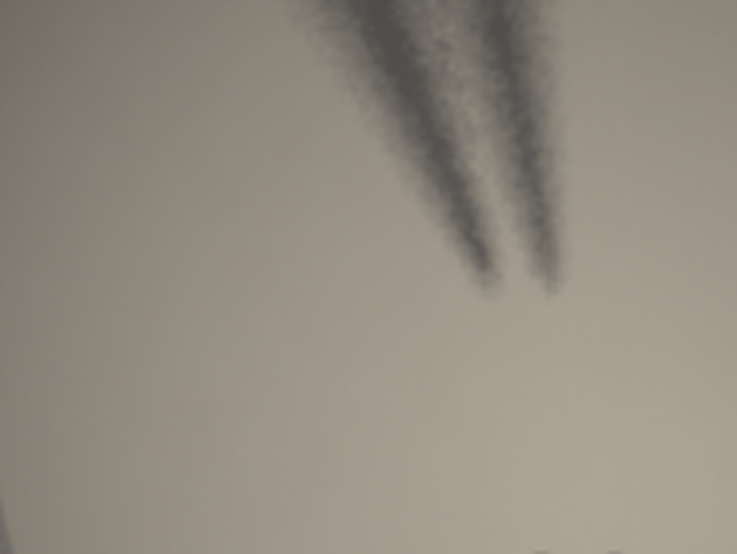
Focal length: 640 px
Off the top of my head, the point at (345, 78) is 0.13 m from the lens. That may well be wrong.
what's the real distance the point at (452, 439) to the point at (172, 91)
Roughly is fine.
0.14 m

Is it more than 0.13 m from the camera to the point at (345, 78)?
yes

